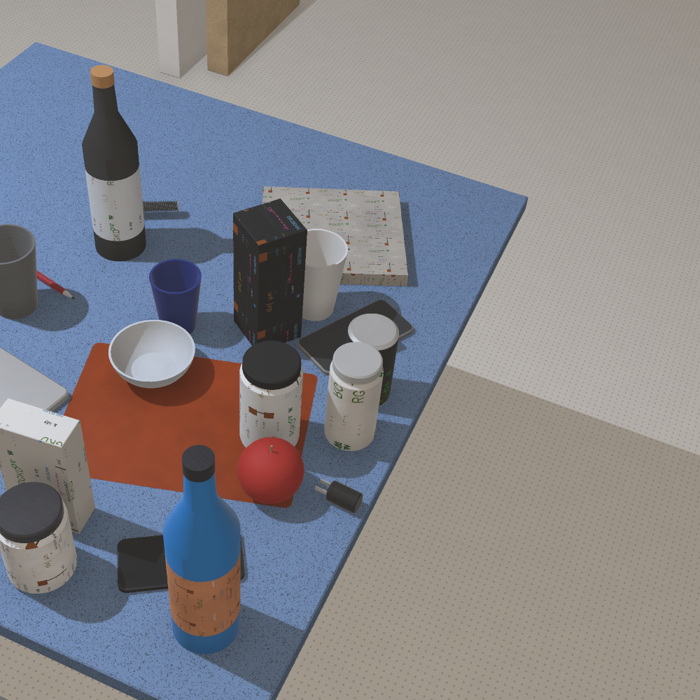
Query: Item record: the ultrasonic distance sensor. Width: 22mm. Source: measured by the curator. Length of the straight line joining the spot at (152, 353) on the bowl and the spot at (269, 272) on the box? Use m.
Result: 0.213 m
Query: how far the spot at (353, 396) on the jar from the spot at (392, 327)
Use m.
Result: 0.124 m
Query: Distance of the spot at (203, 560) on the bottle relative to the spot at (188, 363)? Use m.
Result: 0.421 m
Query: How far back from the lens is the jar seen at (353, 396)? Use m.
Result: 1.261 m
